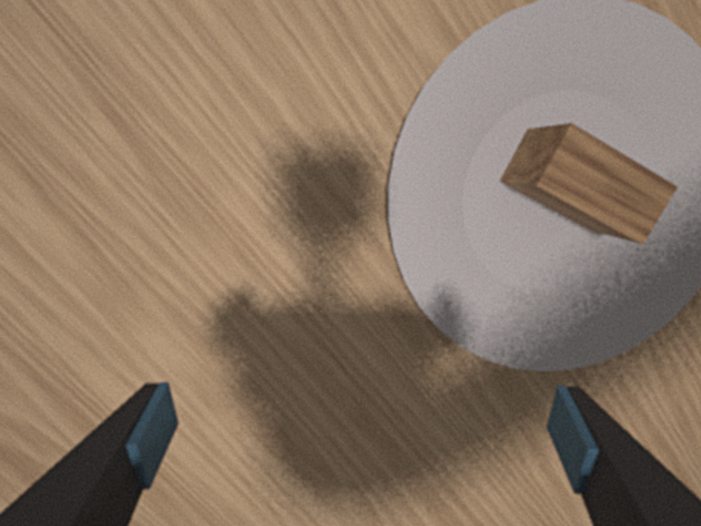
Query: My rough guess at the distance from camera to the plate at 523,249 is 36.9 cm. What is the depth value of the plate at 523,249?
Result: approximately 27.1 cm
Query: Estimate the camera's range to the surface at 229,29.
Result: approximately 23.8 cm
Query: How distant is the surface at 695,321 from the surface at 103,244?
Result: approximately 34.7 cm
